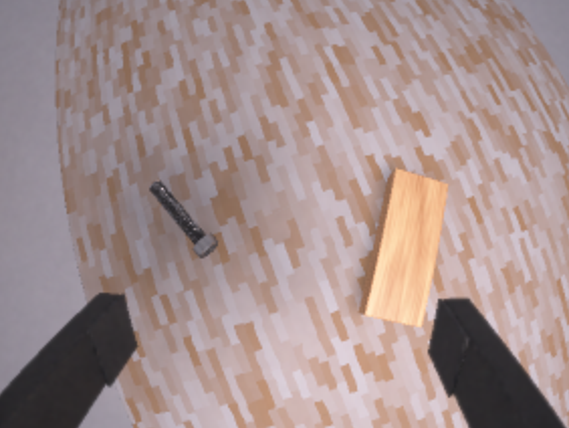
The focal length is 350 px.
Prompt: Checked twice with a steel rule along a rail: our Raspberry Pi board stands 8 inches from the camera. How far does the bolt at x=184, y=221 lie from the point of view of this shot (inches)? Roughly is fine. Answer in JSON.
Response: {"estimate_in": 13}

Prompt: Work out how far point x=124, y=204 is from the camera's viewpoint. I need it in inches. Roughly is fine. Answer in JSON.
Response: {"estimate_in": 14}

